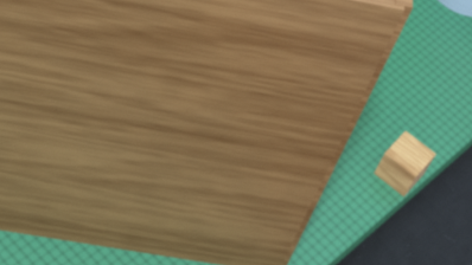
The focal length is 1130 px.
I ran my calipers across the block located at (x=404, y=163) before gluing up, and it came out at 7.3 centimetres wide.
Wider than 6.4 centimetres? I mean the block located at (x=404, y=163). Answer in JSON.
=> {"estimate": true}
